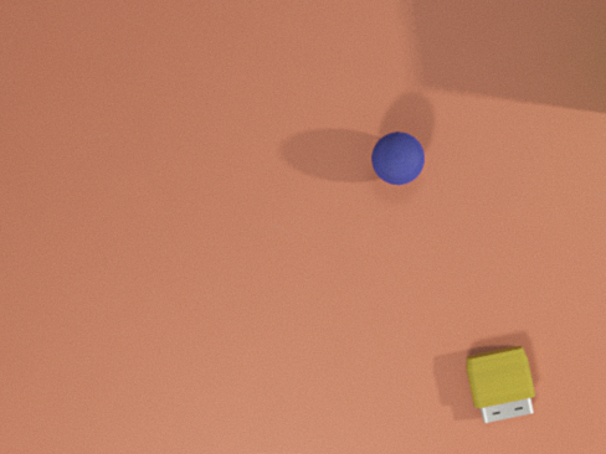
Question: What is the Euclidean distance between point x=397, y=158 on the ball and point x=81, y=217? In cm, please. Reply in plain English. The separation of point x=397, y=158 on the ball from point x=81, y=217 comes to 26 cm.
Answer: The answer is 26 cm.

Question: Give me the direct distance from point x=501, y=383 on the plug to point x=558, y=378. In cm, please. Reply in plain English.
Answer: It comes to 5 cm.

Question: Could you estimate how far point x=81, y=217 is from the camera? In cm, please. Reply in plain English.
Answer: That's 59 cm.

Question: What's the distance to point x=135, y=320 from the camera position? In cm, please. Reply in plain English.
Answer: The camera is 58.7 cm from point x=135, y=320.

